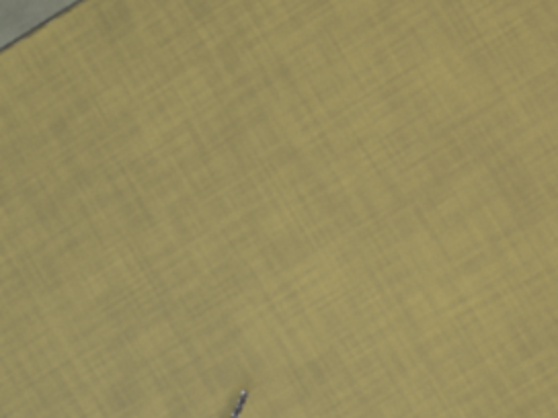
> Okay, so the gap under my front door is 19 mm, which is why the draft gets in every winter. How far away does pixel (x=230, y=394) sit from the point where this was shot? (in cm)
21.8 centimetres
